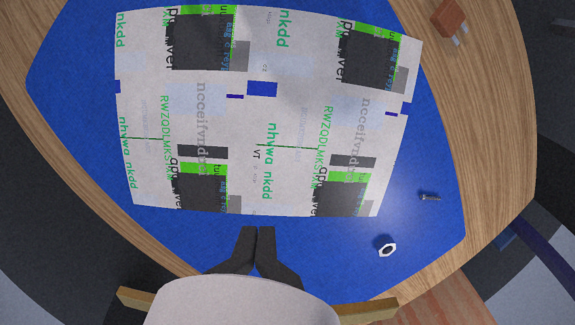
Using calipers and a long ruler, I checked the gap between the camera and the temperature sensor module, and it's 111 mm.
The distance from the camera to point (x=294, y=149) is 230 mm.
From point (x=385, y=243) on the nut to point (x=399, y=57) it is 230 mm.
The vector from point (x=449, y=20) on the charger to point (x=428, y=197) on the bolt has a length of 212 mm.
